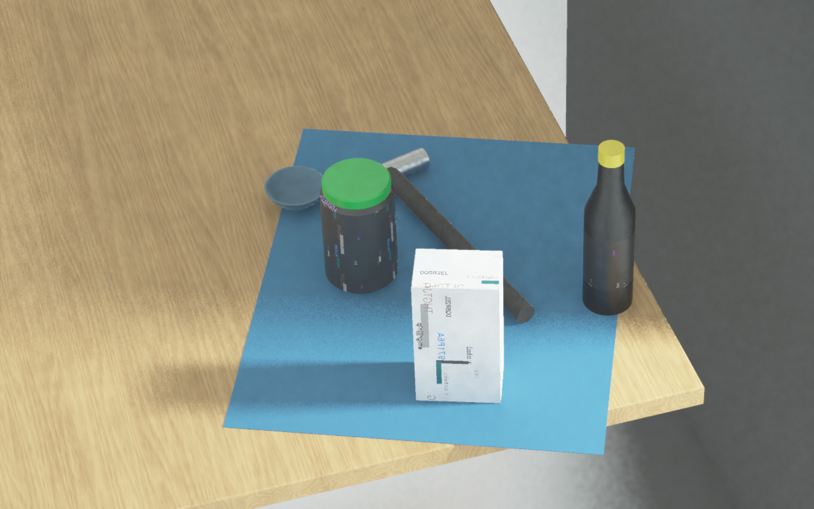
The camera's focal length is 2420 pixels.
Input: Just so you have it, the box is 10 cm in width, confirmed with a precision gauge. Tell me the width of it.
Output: 10 cm
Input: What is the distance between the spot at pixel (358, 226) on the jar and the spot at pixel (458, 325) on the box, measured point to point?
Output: 22 cm
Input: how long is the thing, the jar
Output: 16 cm
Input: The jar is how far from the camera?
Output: 284 cm
